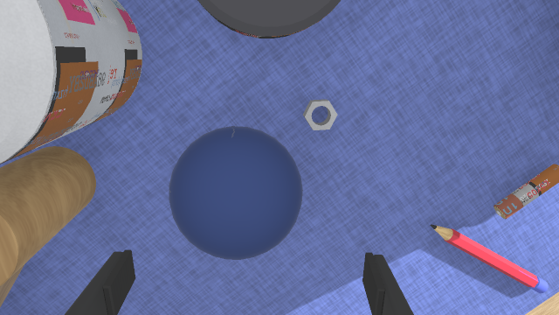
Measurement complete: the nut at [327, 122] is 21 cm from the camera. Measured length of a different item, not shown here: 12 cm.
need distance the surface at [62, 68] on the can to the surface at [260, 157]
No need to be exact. 8 cm.
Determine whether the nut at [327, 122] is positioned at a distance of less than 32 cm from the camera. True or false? True.
